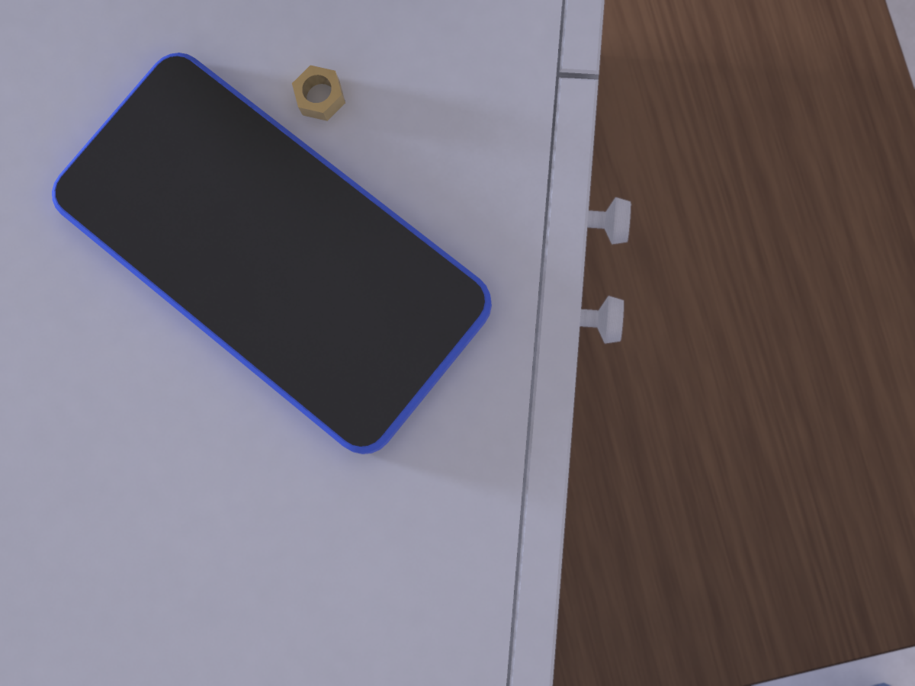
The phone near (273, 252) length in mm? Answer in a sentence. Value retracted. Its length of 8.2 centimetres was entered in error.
The longest visible dimension of the phone near (273, 252) is 151 mm.
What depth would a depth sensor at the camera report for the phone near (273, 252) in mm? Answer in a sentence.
The distance from the camera to the phone near (273, 252) is 419 mm.
